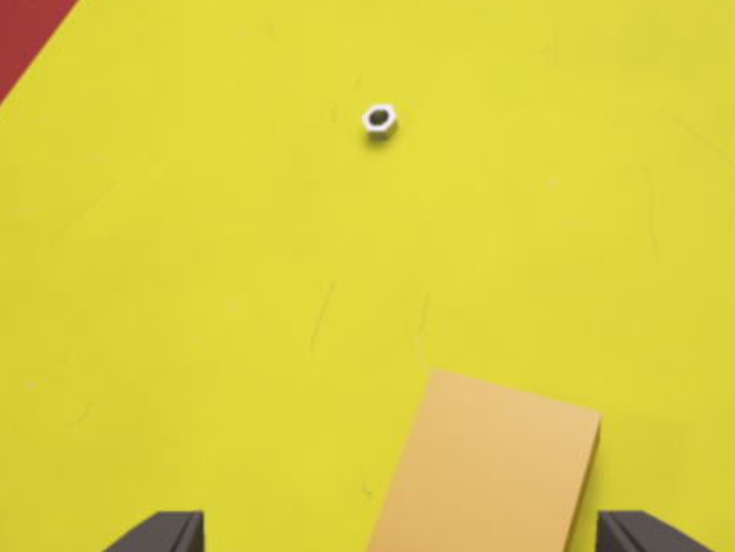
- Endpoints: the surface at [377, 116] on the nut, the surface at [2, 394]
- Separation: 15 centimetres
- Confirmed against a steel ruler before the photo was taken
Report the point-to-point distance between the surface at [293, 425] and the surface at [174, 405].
Around 4 centimetres
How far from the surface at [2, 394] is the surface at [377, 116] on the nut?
15 centimetres
